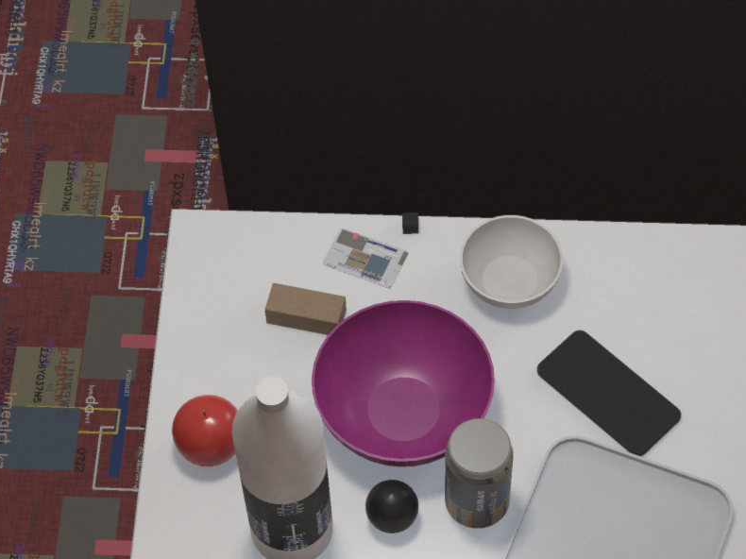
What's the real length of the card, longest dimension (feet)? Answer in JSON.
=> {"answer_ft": 0.3}
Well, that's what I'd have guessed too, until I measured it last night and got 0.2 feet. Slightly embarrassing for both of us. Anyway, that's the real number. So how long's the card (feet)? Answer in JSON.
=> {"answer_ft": 0.2}
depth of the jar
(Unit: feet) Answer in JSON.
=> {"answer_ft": 4.8}
